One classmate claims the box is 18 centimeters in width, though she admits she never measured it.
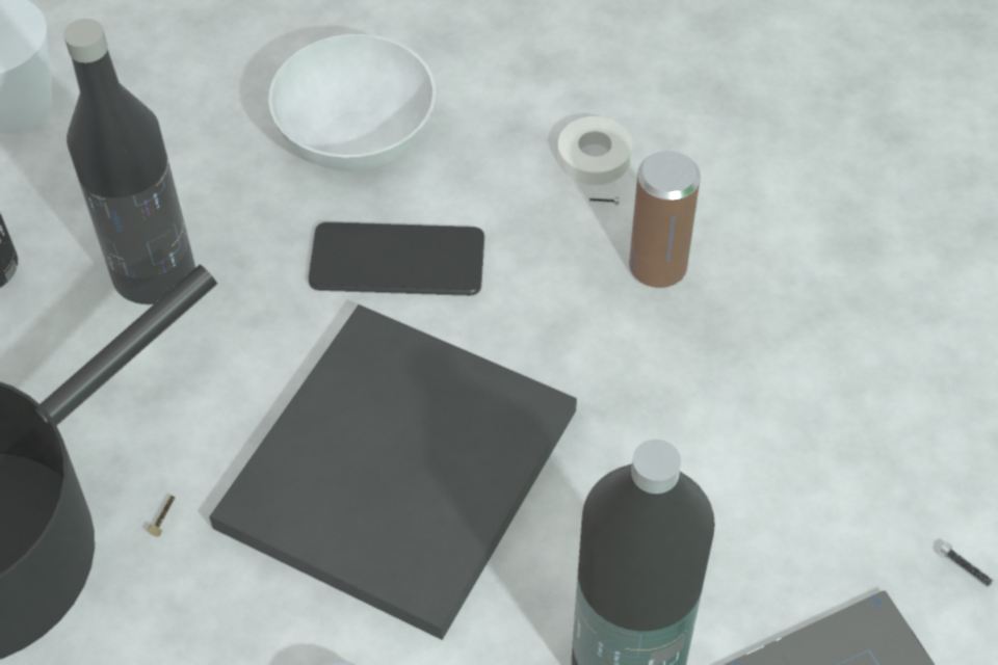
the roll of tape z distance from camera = 155 centimeters
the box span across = 22 centimeters
